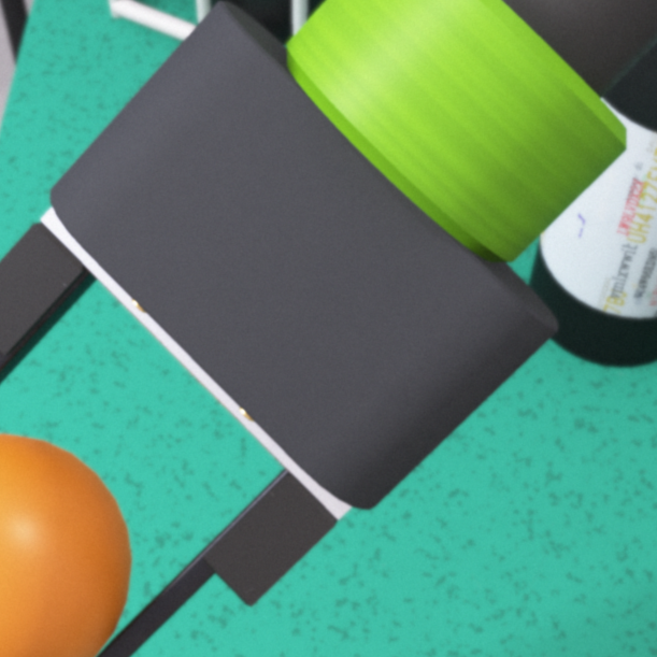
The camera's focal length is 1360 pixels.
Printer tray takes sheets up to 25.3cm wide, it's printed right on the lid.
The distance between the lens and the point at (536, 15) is 27.4cm.
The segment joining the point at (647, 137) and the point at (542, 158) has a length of 22.6cm.
